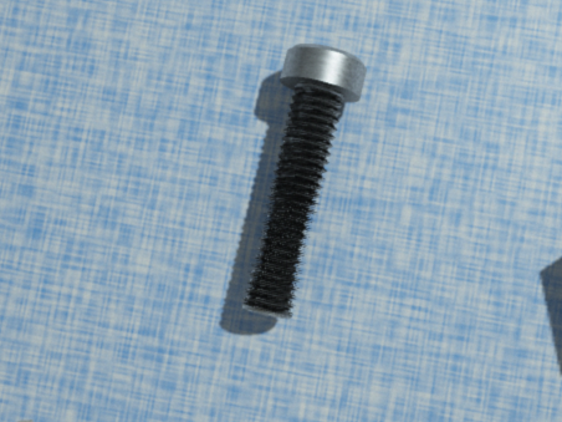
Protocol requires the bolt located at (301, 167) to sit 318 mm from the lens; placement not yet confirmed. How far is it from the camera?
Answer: approximately 255 mm
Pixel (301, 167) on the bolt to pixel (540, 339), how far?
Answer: approximately 112 mm
